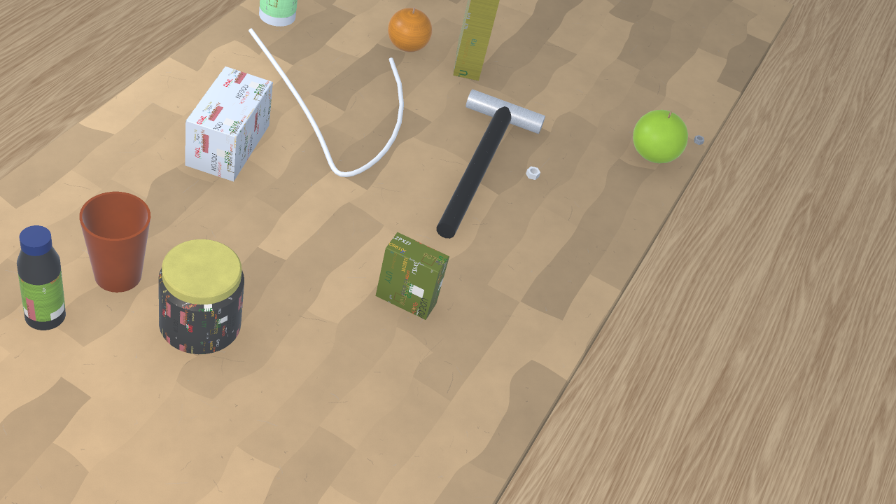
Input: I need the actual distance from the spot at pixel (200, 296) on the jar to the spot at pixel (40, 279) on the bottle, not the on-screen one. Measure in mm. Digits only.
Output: 162
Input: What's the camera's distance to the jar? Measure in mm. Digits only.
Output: 1126
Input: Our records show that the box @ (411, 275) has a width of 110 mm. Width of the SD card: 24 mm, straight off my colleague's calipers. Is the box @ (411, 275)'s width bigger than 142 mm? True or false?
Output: False.
